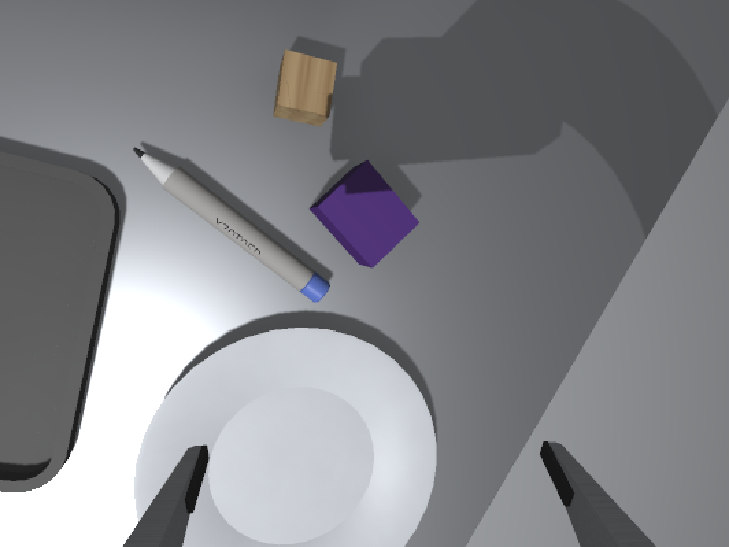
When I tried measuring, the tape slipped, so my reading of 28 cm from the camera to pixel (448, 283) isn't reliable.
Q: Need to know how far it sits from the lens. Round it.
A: 32 cm
